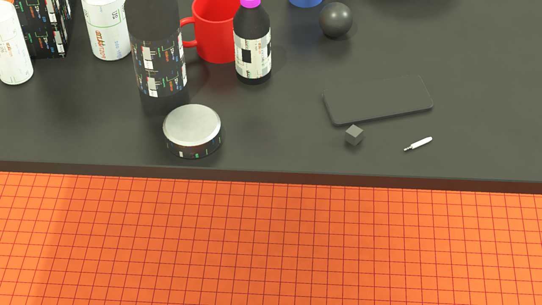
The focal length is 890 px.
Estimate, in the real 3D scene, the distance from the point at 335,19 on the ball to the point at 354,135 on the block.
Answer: 0.23 meters
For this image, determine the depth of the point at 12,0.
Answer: 2.62 meters
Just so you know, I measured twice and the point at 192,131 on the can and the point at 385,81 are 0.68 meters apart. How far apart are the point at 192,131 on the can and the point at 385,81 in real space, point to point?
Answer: 0.68 meters
